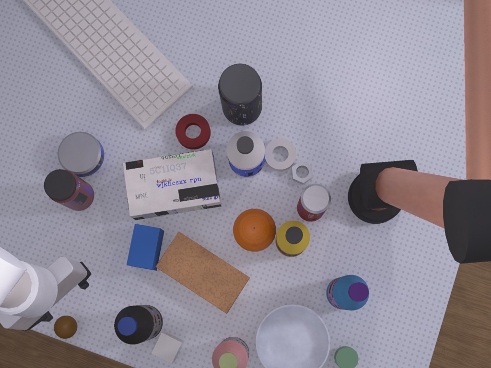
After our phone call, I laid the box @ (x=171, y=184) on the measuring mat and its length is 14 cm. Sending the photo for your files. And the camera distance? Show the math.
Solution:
Physical size = 14.0 cm, as given
Opposite edges: (126, 191), (217, 177)
Size in pixels = sqrt((217 - 126)^2 + (191 - 177)^2) = 92 px
Focal length ≈ 680 px
Distance from the camera = focal length * physical size / size in pixels = 680 * 14.0 / 92 = 103.5 cm
